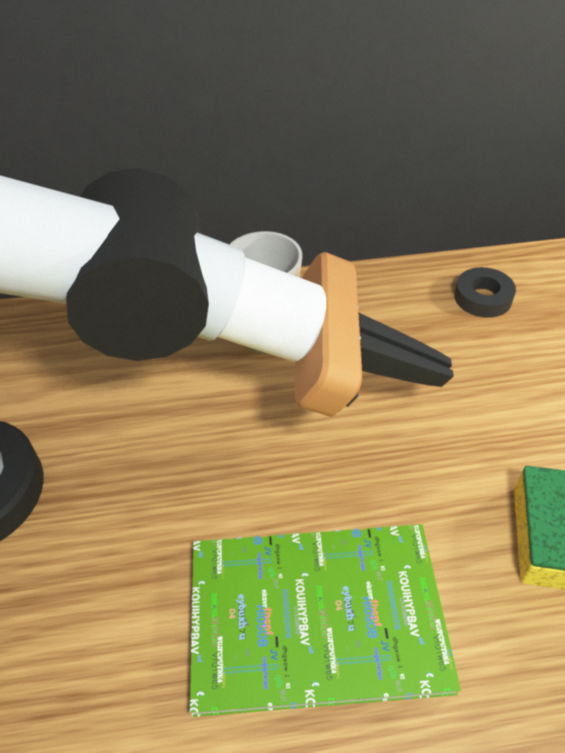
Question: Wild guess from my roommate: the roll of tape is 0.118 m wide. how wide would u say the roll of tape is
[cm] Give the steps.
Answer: Depth ≈ 74.3 cm
Edge pixels: (456, 285), (513, 299)
Apparent span = √((513 − 456)² + (299 − 285)²) = 59 px
Focal length ≈ 660 px
True span = depth × apparent span / focal length = 74.3 × 59 / 660 = 6.6 cm
